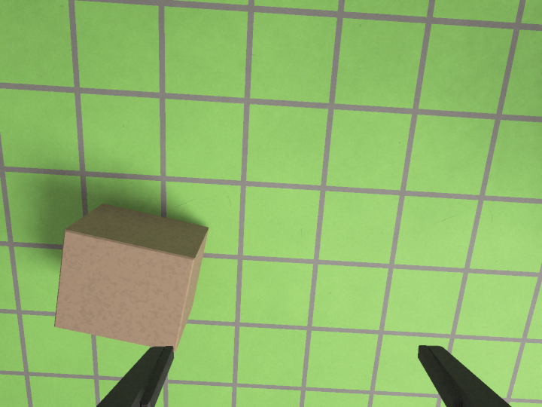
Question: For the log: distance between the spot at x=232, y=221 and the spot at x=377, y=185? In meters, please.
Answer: 0.093 m

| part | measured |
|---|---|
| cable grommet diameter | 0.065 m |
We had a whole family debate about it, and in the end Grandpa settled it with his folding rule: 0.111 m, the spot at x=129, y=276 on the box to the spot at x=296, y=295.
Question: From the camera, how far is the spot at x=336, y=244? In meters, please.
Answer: 0.263 m

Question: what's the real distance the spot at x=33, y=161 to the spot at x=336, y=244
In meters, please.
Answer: 0.194 m

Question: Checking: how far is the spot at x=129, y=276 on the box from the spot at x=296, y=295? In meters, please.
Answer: 0.111 m

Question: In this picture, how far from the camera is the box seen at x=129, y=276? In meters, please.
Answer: 0.214 m

